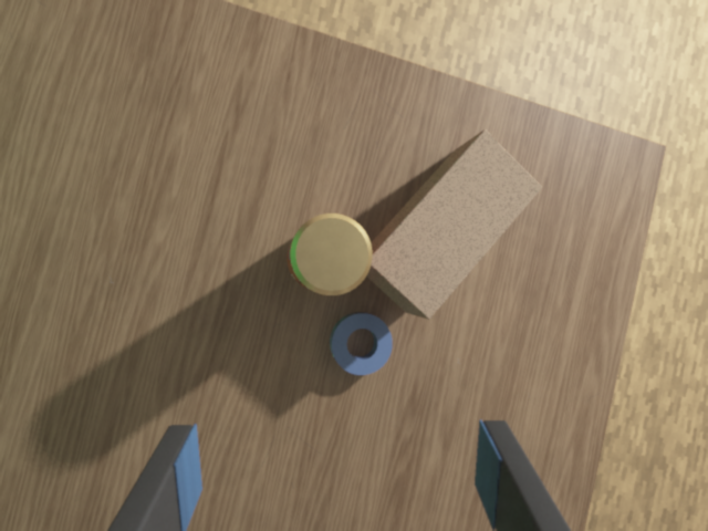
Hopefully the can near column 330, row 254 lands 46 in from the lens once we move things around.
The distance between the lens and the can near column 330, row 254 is 15 in.
